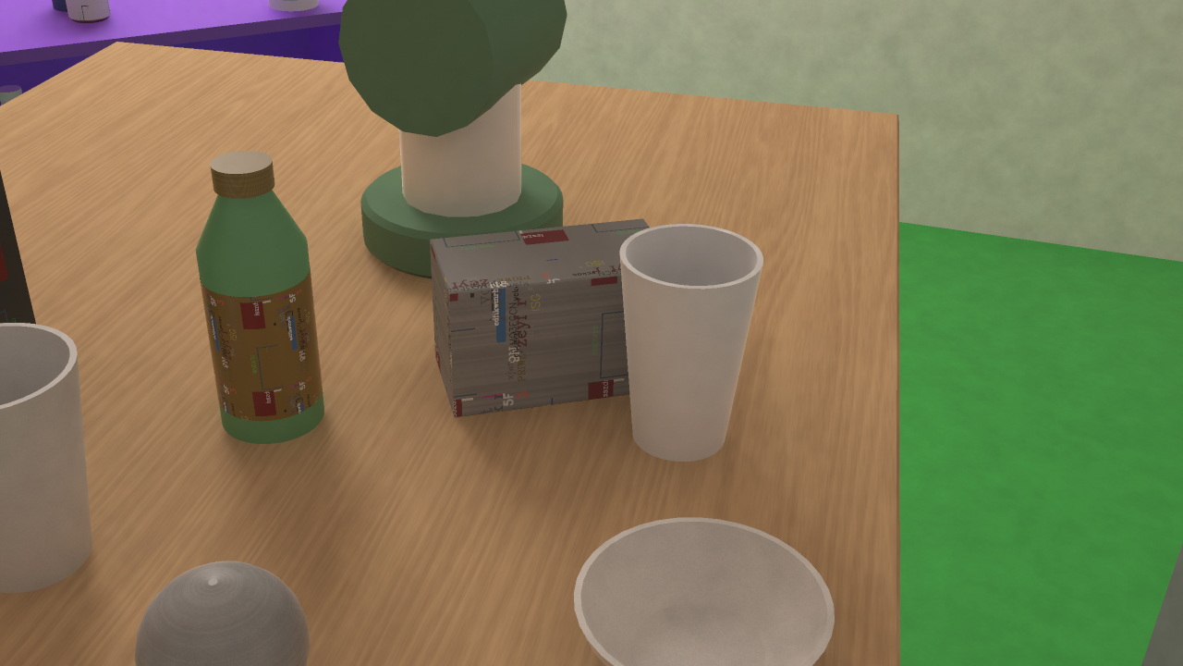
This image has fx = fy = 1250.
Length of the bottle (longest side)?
0.16 metres

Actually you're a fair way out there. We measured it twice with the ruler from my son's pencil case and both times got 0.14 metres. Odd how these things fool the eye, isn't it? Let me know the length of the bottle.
0.14 metres

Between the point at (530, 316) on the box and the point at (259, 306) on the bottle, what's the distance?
0.13 metres

